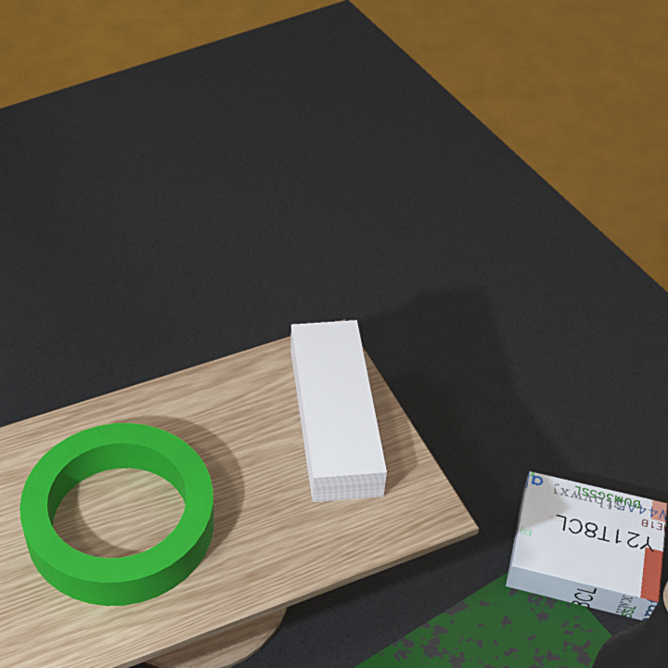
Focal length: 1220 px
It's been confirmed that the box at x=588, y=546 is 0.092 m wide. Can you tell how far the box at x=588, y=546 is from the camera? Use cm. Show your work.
Physical size = 9.2 cm, as given
Endpoints: (517, 529), (662, 563)
Apparent size = √((662 - 517)² + (563 - 529)²) = 149 px
Depth = focal length × physical size / apparent size = 1220 × 9.2 / 149 = 75.3 cm
